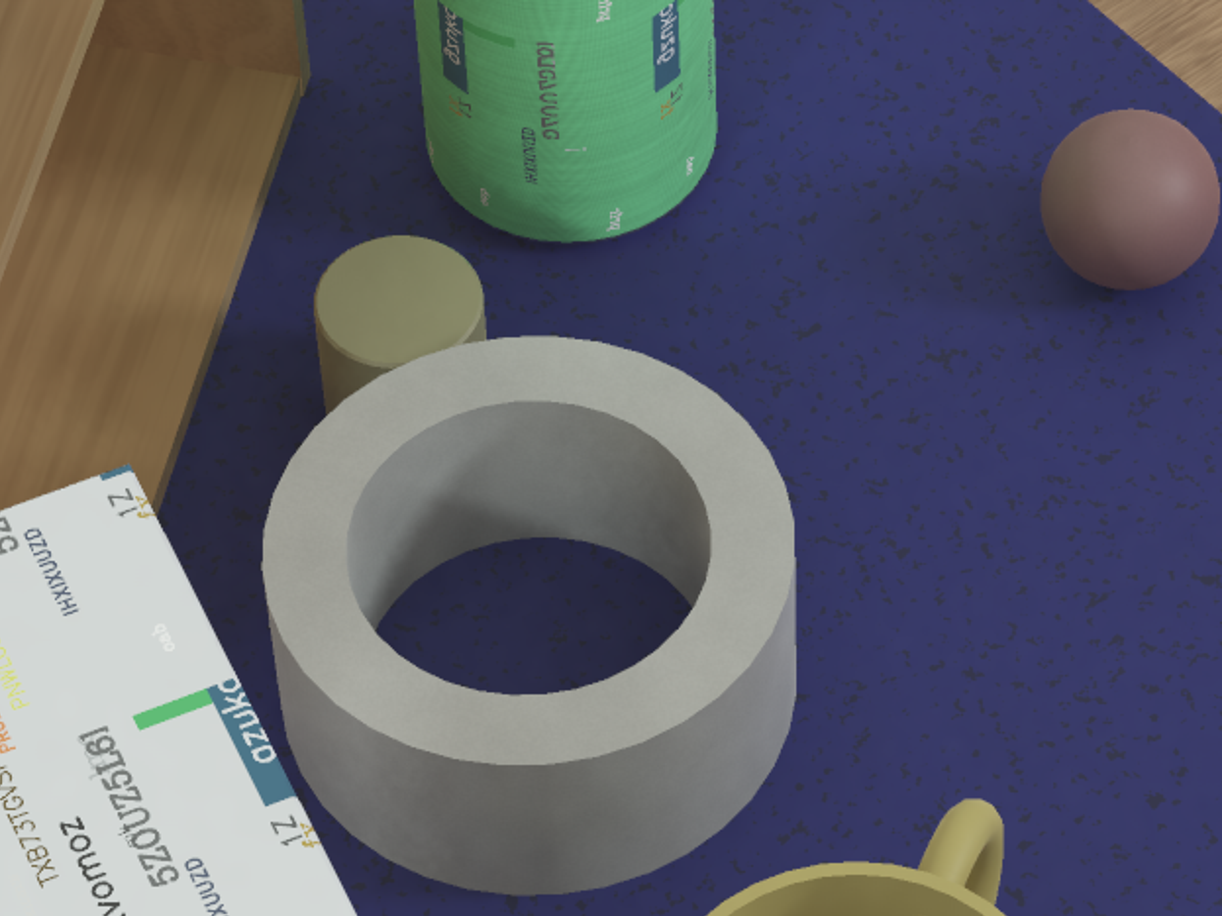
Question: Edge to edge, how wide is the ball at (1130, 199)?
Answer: Approximately 0.04 m.

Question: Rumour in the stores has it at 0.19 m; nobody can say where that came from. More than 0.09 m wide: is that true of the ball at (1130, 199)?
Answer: no

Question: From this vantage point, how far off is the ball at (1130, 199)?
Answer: The camera is 1.28 m from the ball at (1130, 199).

